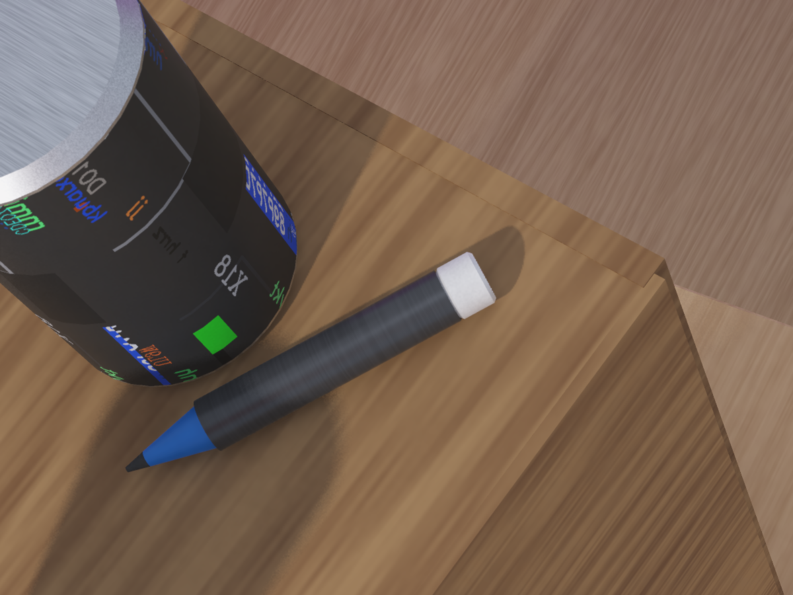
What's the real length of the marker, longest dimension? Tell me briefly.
Somewhere around 11 centimeters.

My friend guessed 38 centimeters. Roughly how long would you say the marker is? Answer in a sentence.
I'd put the marker at 11 centimeters.

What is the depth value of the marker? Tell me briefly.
44 centimeters.

